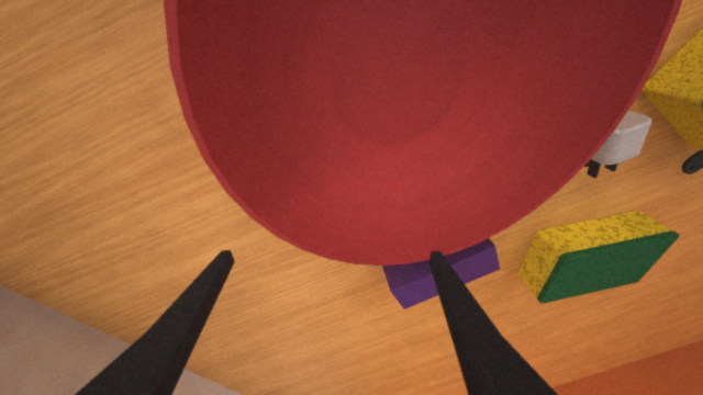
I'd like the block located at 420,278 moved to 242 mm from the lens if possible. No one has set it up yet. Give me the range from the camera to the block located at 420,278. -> about 201 mm
